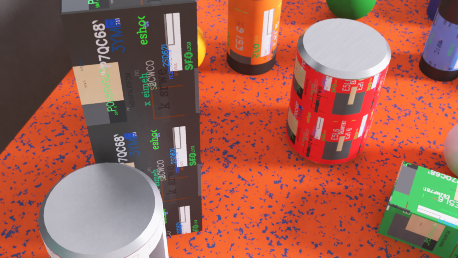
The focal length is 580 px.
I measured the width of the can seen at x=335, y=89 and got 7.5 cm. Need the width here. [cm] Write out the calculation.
Real size ≈ 7.5 cm (from the question)
Answer: 7.5 cm
